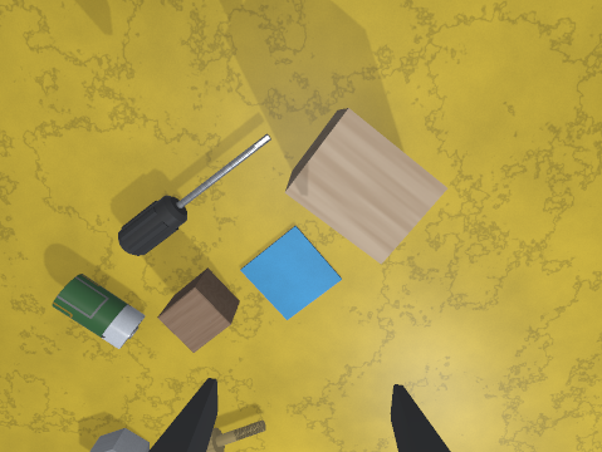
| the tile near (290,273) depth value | 260 millimetres |
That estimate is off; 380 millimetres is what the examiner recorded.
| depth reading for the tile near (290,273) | 380 millimetres |
